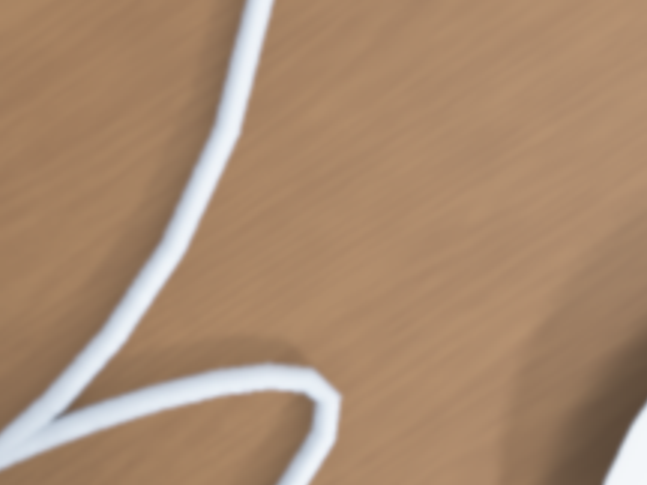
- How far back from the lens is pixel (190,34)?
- Approximately 27cm.
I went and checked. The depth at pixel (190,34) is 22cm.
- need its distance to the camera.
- The camera is 22cm from pixel (190,34).
